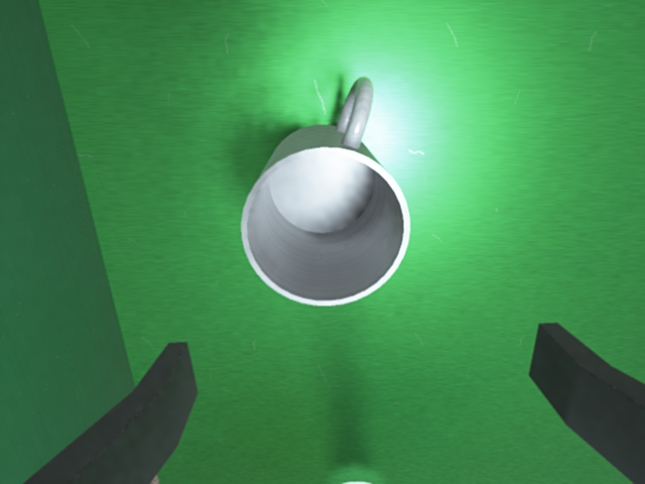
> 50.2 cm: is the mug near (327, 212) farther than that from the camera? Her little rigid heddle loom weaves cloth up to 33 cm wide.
no
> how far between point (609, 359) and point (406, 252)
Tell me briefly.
Straight-line distance, point (609, 359) to point (406, 252): 24.7 cm.
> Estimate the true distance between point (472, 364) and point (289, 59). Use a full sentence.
A string stretched from point (472, 364) to point (289, 59) would measure 32.8 cm.
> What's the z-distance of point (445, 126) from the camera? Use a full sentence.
The camera is separated from point (445, 126) by 29.5 cm.
